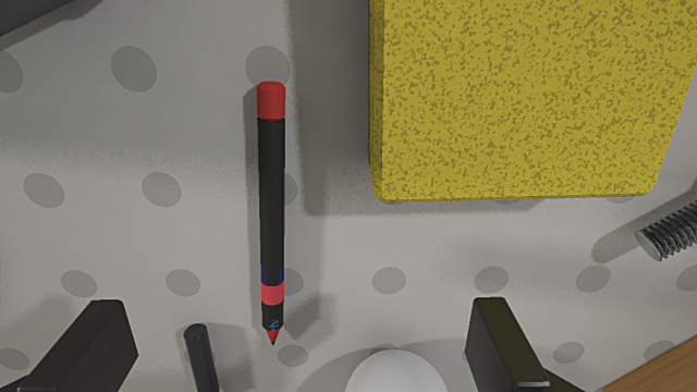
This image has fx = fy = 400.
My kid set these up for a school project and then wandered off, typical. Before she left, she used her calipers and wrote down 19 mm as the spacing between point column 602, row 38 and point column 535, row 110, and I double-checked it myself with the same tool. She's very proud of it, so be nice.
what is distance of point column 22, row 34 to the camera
Roughly 107 mm
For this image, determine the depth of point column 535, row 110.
Roughly 92 mm
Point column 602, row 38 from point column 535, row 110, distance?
19 mm
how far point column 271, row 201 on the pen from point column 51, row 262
Roughly 84 mm
